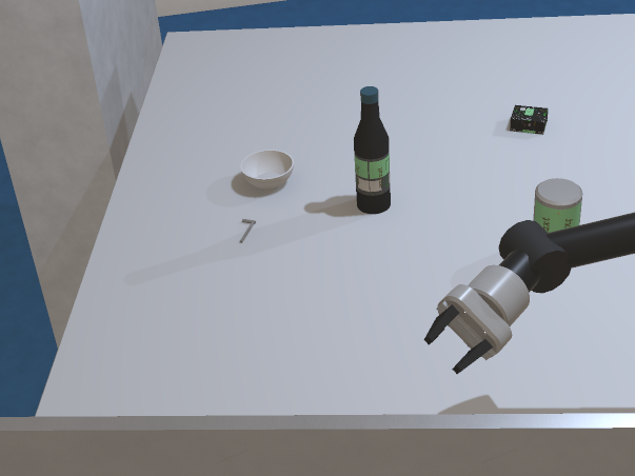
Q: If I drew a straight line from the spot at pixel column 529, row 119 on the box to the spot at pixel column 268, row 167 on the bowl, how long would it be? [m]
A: Just about 0.5 metres.
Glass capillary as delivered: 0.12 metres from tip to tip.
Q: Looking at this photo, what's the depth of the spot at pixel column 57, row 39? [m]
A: I'd estimate 2.3 metres.
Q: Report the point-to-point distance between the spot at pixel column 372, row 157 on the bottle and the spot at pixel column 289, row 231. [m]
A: approx 0.2 metres
